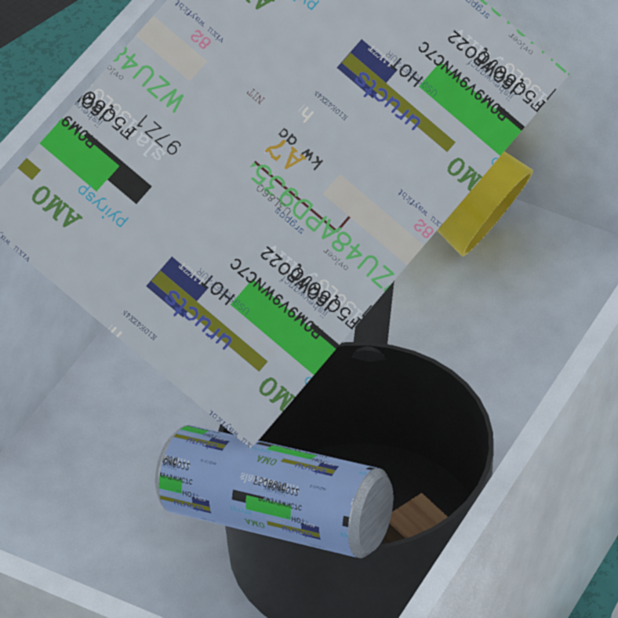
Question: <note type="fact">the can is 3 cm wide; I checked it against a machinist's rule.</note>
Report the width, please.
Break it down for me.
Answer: Real size = 3.0 cm (from the question)
There's nothing to calculate: the width is 3.0 cm.
